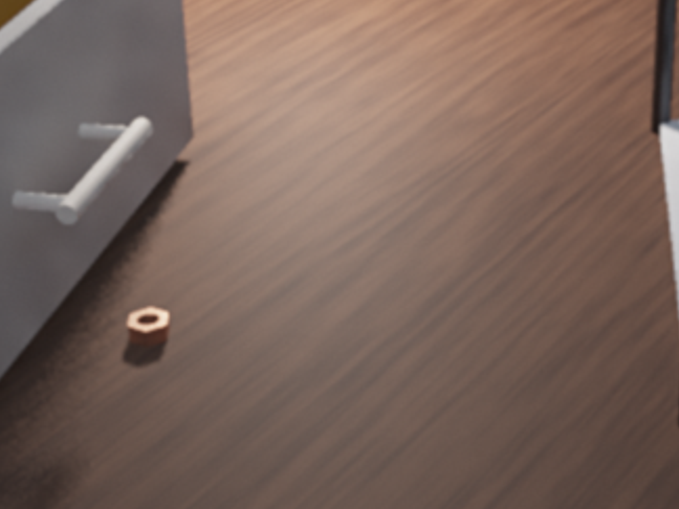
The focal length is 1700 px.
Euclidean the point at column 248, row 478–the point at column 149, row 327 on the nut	13 cm.
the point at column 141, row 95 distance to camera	99 cm.
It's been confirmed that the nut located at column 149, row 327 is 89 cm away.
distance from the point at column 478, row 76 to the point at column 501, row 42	6 cm.
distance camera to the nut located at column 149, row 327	89 cm.
